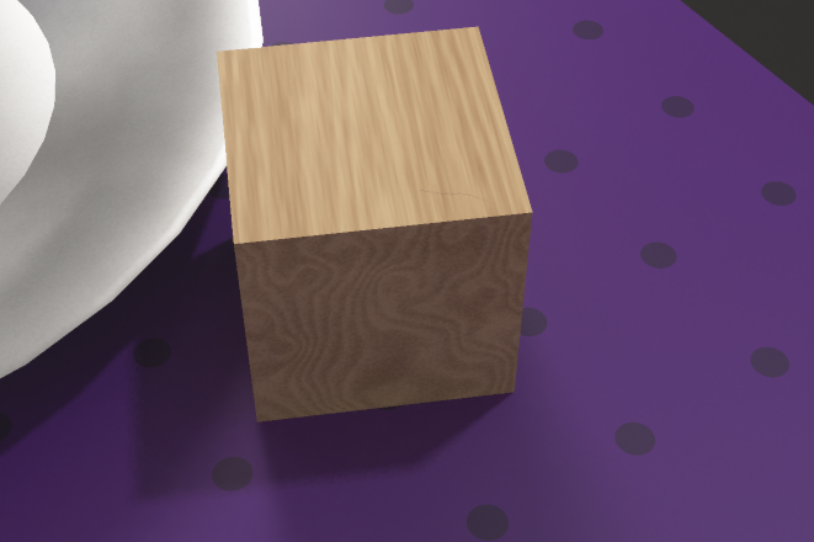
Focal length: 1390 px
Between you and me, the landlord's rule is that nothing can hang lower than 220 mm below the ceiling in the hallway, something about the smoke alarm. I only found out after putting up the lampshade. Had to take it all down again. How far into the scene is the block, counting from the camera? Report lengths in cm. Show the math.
True span ~ 5.3 cm
Endpoints: (233, 237), (529, 204)
Span in the image = sqrt((529 - 233)**2 + (237 - 204)**2) = 298 px
Distance = focal length * true span / span in the image = 1390 * 5.3 / 298 = 24.7 cm
